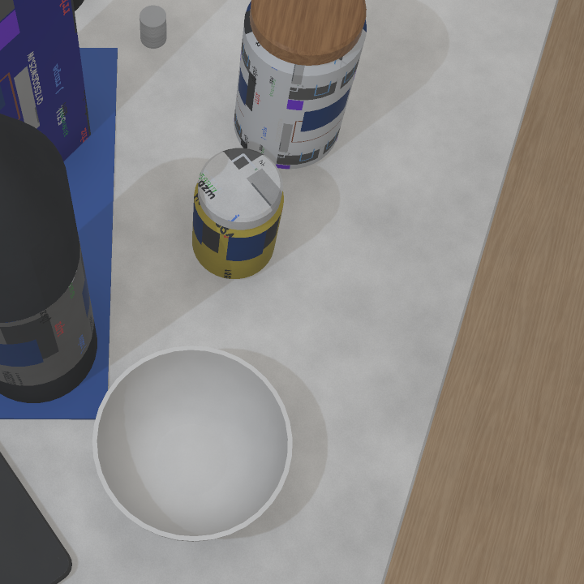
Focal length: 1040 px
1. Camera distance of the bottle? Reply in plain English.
Somewhere near 0.508 metres.
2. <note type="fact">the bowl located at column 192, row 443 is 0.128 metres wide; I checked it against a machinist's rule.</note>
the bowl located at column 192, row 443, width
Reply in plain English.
The answer is 0.128 metres.
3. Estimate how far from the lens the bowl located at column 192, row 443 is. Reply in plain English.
It's 0.716 metres away.
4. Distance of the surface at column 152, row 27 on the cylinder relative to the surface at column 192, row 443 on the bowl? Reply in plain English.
It comes to 0.334 metres.
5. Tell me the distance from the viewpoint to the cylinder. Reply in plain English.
The camera is 0.824 metres from the cylinder.
